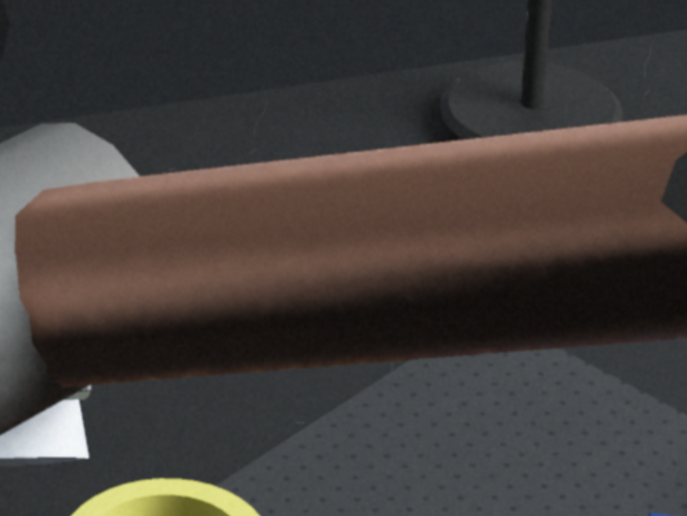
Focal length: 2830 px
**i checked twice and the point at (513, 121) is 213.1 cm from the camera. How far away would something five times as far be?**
Going by the figure you gave, it's 1065.5 cm.

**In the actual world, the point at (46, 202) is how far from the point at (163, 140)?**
103.1 cm

